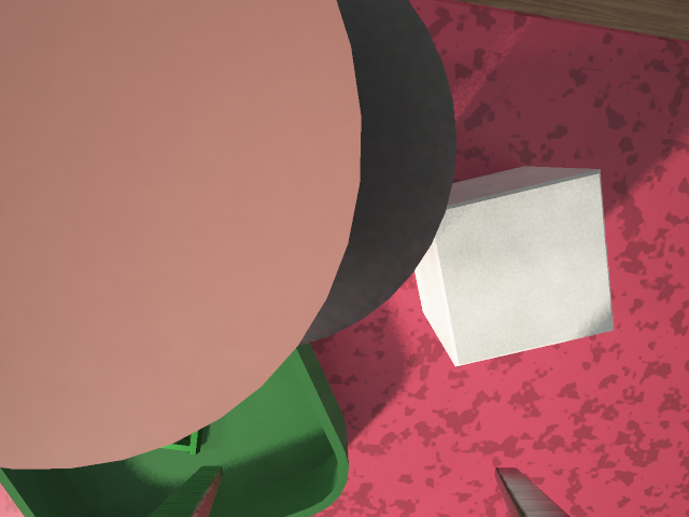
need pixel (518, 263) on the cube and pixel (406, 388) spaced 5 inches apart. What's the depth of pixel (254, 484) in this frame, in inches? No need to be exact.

9

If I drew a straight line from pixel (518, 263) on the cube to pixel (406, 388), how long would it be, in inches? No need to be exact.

4

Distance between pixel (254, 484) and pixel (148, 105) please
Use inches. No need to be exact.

9

